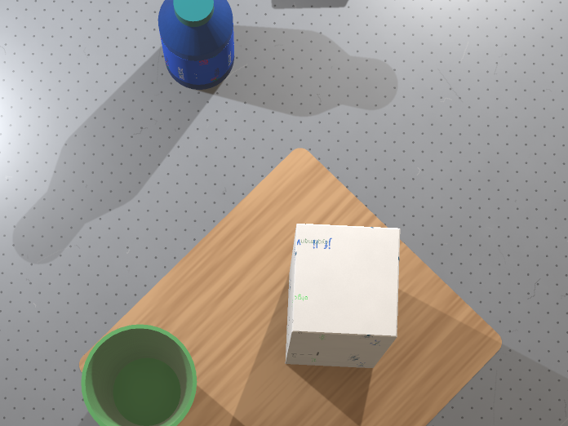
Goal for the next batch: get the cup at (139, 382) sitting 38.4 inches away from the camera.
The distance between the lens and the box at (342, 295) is 40.2 inches.
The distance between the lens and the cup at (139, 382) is 47.6 inches.
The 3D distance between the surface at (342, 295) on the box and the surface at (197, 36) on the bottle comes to 10 inches.
